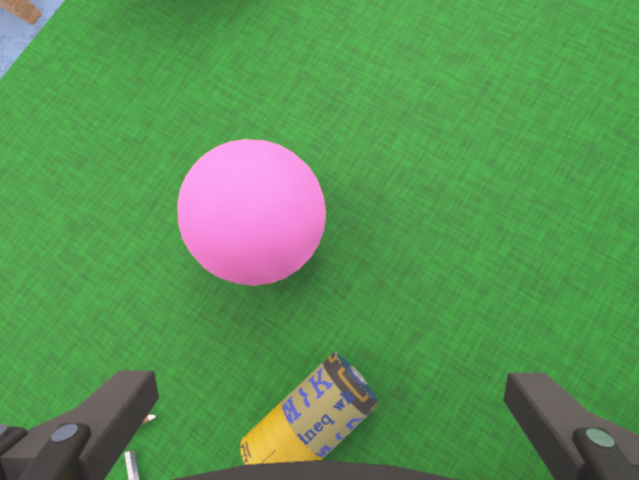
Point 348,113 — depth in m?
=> 0.18 m
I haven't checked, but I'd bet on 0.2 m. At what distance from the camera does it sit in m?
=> 0.18 m
